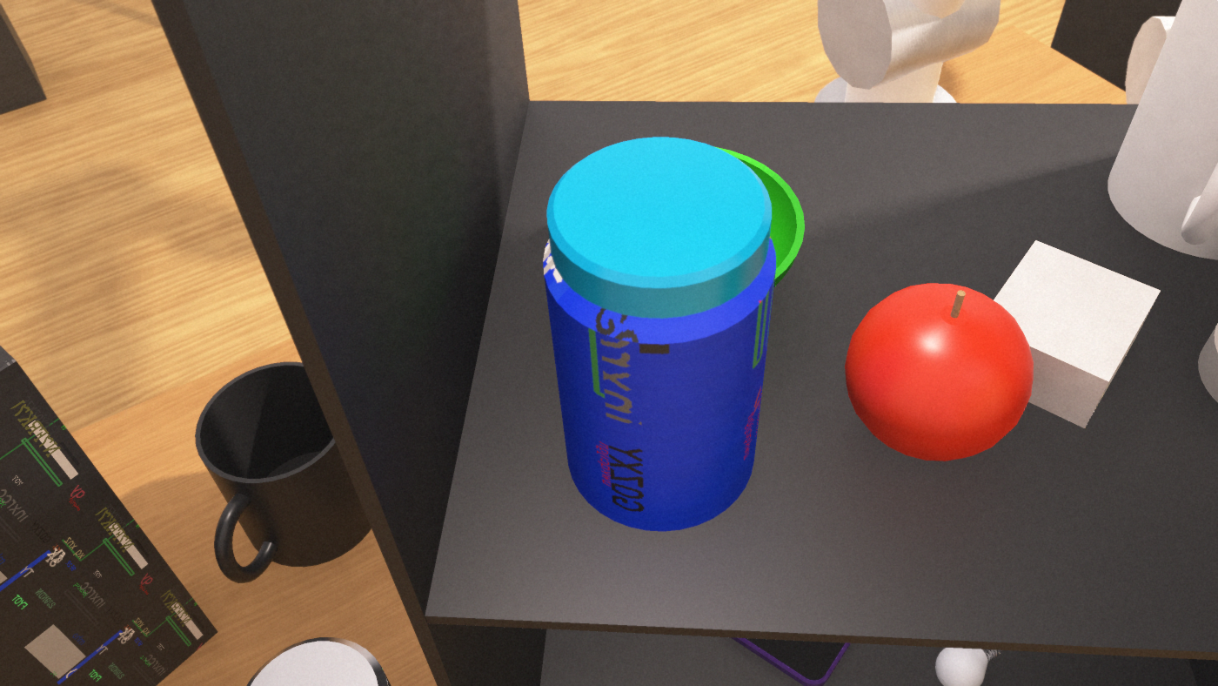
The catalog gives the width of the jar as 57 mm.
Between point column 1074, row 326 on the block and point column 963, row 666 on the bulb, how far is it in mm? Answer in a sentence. A straight line from point column 963, row 666 on the bulb to point column 1074, row 326 on the block would be 262 mm long.
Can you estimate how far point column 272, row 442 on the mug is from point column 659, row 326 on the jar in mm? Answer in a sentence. The vector from point column 659, row 326 on the jar to point column 272, row 442 on the mug has a length of 464 mm.
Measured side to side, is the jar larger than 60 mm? nope
